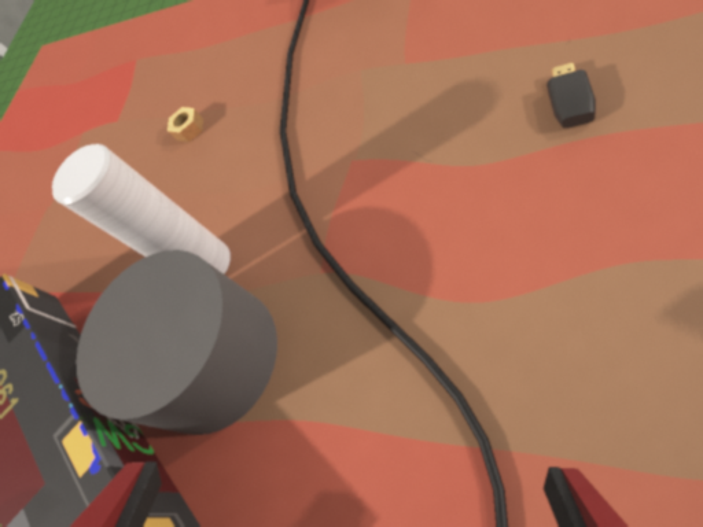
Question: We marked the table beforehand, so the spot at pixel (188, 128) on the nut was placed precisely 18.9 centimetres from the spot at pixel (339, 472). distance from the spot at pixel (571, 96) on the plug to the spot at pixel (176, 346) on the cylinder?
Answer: 16.5 centimetres

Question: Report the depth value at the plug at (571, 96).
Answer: 17.8 centimetres

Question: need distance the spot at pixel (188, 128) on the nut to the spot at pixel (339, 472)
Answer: 18.9 centimetres

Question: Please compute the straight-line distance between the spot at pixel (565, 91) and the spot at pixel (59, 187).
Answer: 18 centimetres

